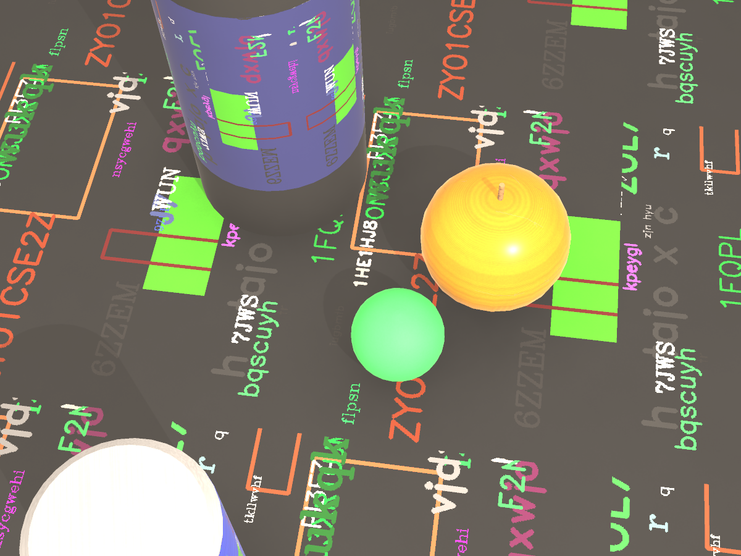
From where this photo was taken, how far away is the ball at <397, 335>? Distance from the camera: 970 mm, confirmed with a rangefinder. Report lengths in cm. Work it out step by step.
Depth ~ 97.0 cm (your figure)
There's nothing to calculate: the depth is 97.0 cm.
